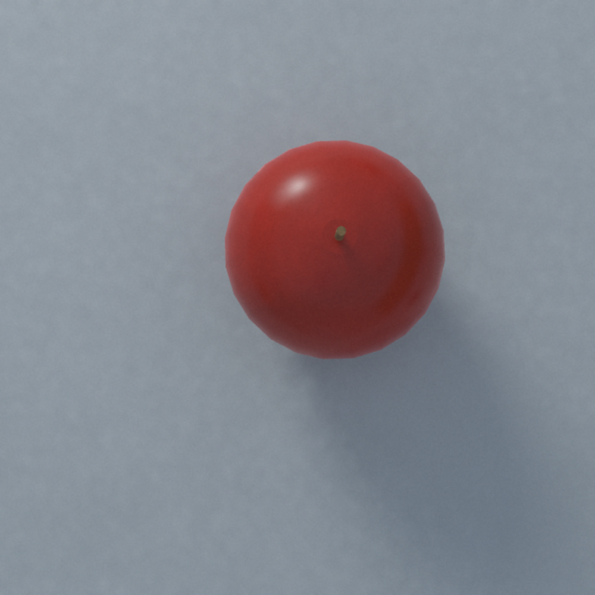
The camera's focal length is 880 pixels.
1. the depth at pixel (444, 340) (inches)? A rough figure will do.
12 inches.
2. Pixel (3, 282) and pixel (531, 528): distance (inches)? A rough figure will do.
8 inches.
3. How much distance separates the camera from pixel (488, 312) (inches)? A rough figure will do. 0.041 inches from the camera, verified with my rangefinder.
I think there's been a mix-up: it looks like 12 inches, not 0.041 inches.
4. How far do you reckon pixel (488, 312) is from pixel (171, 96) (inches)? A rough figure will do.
5 inches.
